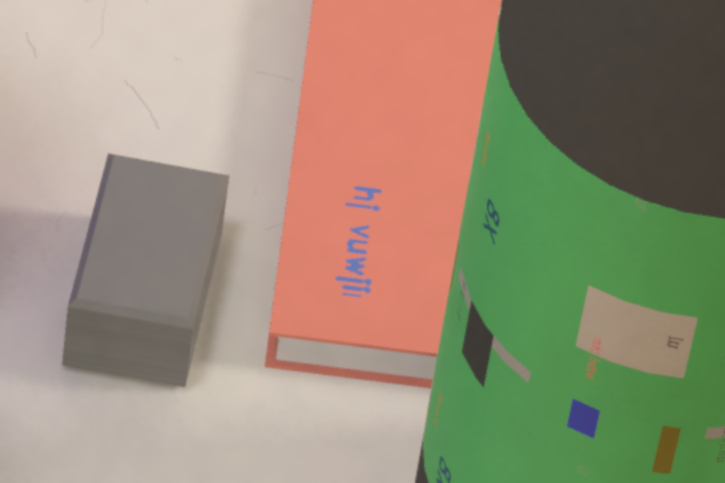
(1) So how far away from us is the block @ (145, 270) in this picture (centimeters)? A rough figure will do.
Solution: Its depth is about 96 centimetres.
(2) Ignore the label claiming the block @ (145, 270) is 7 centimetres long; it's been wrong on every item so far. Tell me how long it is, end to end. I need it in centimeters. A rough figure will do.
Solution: I'd say 4 centimetres.
